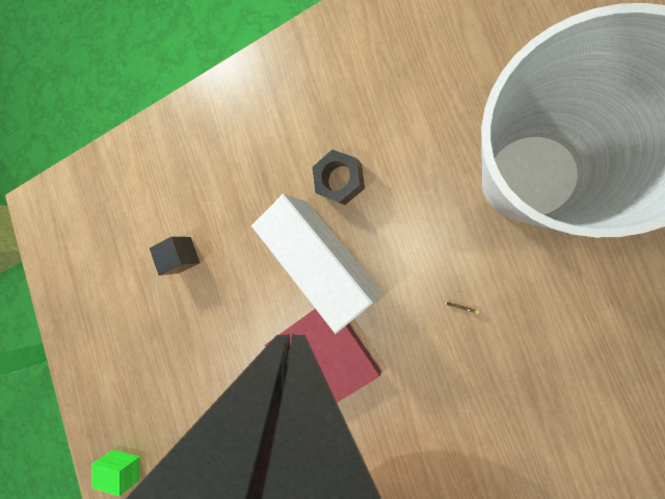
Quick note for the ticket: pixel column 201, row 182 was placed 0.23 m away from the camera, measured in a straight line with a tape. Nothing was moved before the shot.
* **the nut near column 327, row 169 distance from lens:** 0.195 m.
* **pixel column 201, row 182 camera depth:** 0.23 m.
